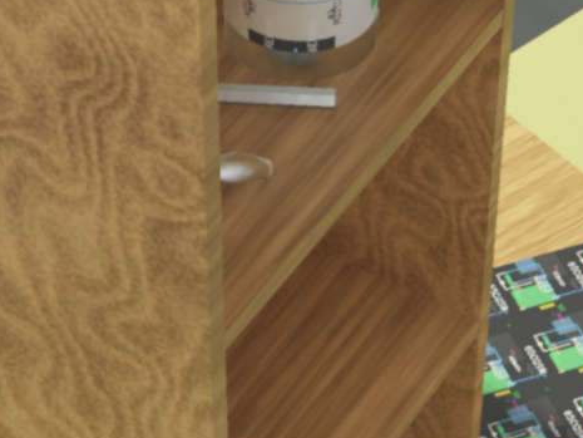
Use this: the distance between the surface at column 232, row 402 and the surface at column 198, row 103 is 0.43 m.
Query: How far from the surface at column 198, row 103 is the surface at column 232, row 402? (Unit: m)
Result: 0.43 m
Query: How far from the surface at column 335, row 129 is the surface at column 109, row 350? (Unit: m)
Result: 0.165 m
